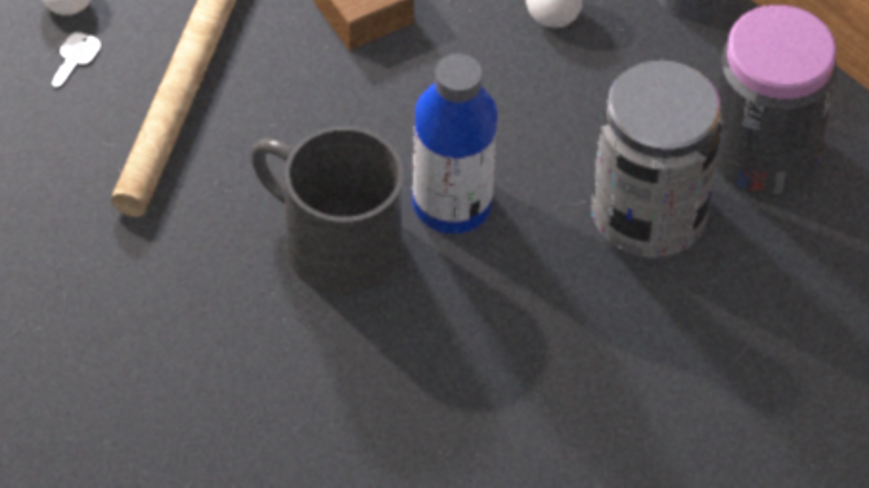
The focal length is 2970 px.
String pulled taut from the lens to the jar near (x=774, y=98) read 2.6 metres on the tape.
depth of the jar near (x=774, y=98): 2.6 metres
